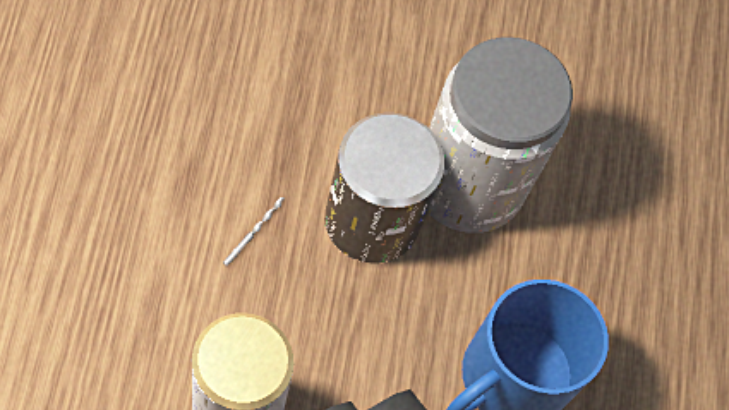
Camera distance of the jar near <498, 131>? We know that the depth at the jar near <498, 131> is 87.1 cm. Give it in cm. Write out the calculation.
Distance from the camera ≈ 87.1 cm, as given
No estimate is needed, so the answer is 87.1 cm.
